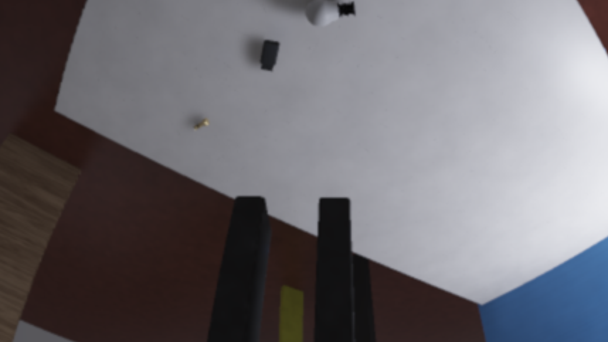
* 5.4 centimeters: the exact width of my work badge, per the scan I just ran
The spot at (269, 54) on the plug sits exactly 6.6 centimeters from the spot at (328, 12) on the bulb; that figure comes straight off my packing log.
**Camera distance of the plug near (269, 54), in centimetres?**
31.6

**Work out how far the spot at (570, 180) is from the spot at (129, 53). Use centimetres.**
53.7

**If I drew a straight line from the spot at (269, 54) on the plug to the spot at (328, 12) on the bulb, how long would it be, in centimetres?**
6.6

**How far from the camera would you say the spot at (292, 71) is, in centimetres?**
33.6

